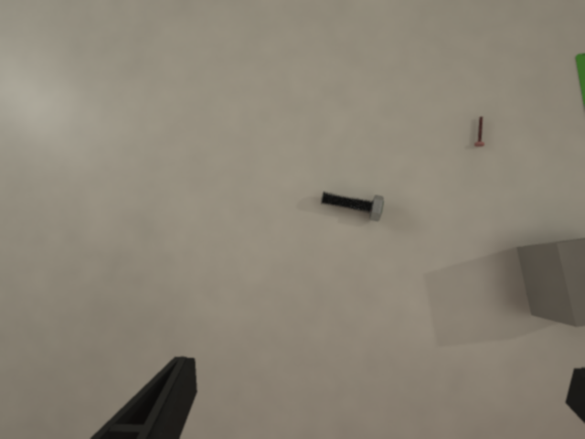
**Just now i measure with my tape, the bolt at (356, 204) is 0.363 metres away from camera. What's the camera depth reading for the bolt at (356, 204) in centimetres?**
36.3

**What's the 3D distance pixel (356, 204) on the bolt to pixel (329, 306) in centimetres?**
10.7

